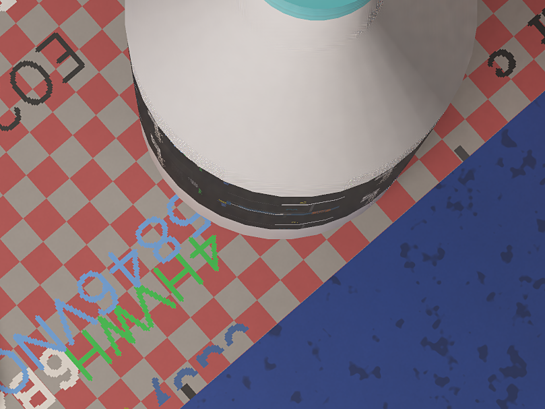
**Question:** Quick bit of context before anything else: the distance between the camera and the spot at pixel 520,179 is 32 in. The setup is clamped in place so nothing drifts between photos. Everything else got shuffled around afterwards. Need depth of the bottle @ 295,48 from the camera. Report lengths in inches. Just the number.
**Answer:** 23.7

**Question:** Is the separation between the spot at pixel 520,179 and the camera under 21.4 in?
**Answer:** No

